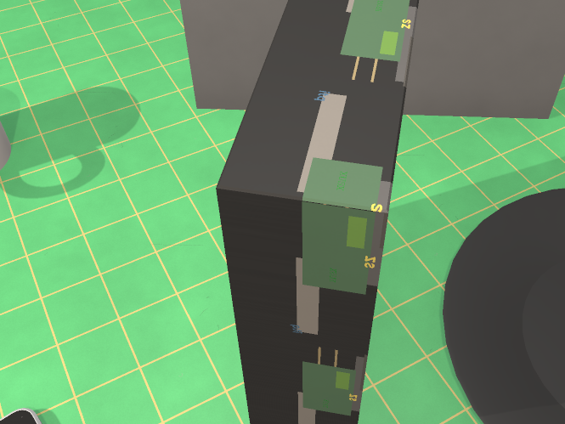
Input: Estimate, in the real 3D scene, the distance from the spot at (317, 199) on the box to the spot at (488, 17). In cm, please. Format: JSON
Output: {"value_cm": 33.5}
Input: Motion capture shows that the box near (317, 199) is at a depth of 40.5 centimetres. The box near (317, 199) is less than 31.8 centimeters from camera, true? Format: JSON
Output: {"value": false}
